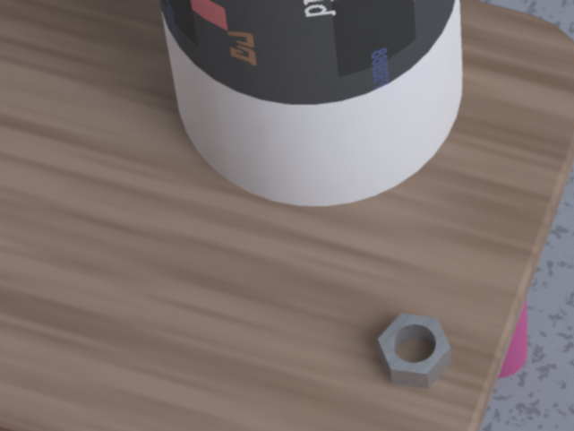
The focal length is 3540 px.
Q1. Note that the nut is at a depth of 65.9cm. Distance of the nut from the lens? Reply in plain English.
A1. The distance from the camera to the nut is 65.9cm.

